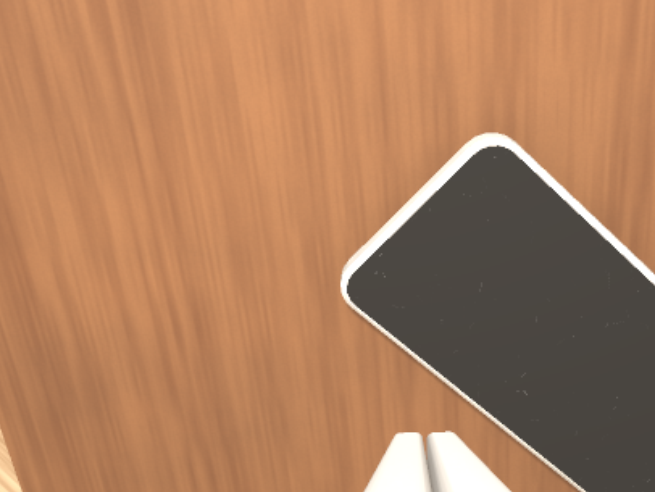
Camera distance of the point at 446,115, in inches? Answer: 8.1
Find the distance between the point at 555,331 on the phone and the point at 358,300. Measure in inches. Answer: 2.5
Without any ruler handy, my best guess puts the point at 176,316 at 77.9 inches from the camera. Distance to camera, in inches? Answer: 9.4
